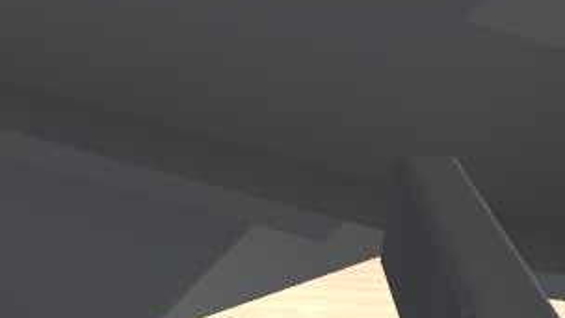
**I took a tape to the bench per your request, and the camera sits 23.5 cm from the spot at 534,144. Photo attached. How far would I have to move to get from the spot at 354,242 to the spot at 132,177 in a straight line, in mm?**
56 millimetres

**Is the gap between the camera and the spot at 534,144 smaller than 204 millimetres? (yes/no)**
no

